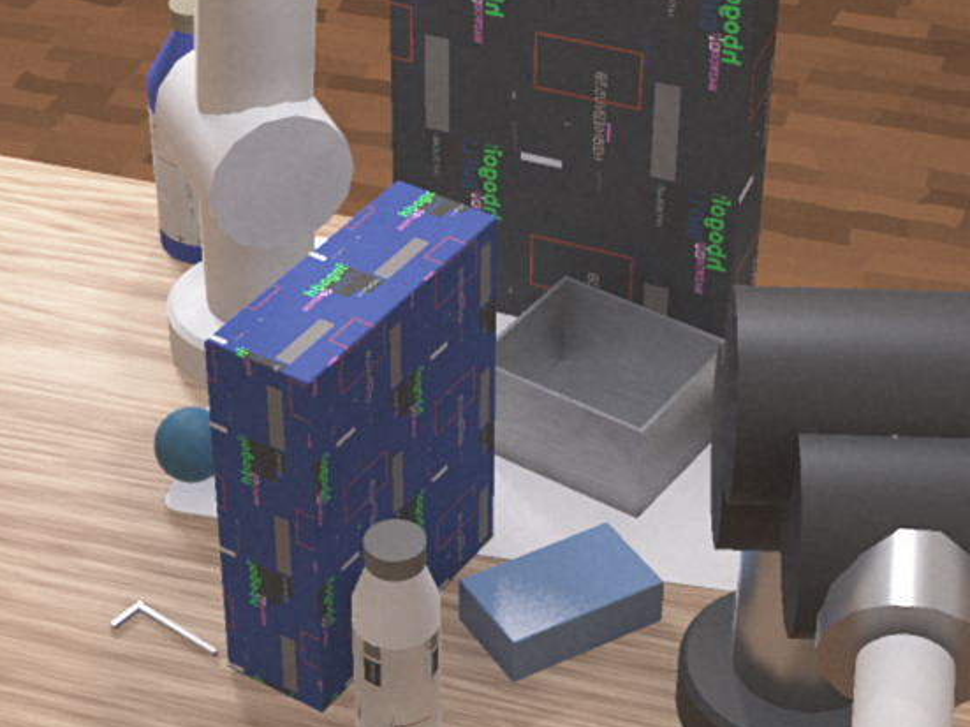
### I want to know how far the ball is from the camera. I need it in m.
Maybe 1.43 meters.

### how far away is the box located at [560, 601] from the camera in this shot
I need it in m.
The camera is 1.34 meters from the box located at [560, 601].

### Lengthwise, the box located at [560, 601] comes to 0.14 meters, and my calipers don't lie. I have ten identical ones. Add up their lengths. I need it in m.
Going by the figure you gave, it's 1.4 meters.

